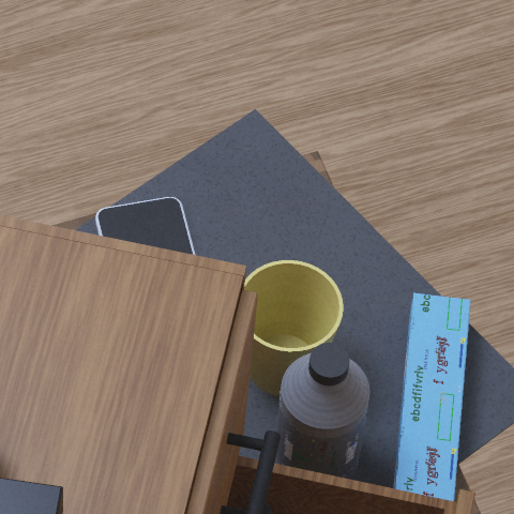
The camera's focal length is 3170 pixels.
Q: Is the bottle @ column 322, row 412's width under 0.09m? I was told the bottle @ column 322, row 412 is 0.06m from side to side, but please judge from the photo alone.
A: yep
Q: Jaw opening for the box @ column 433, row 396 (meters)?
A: 0.05
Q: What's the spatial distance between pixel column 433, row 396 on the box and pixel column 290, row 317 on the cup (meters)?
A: 0.13
